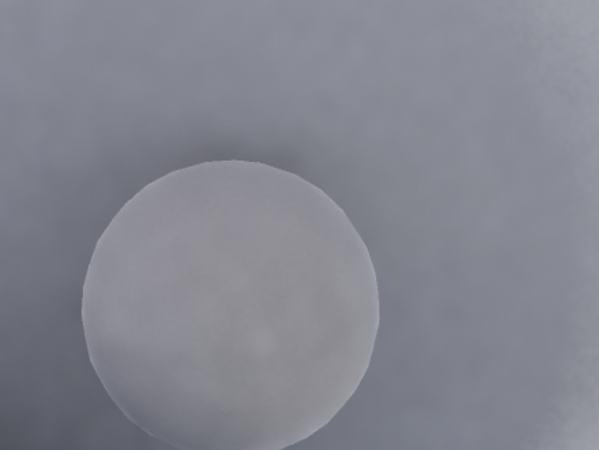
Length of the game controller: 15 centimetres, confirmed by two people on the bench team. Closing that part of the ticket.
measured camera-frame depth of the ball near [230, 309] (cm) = 14
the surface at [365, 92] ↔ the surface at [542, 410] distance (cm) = 7
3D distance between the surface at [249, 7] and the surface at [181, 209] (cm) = 3
